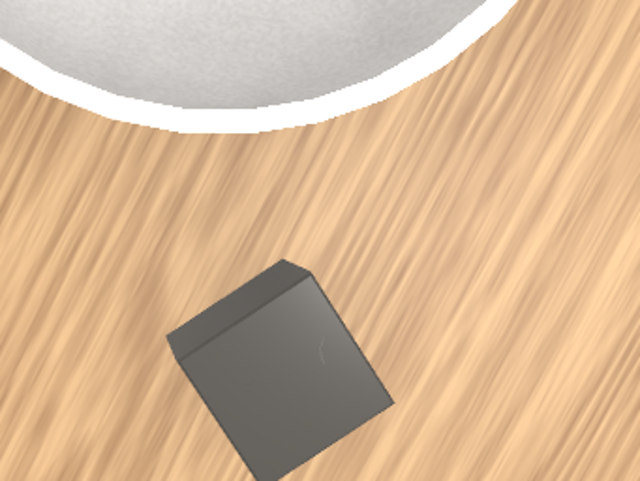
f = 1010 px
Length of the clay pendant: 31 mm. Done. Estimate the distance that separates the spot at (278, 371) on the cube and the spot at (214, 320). 13 mm
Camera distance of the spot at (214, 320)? 143 mm
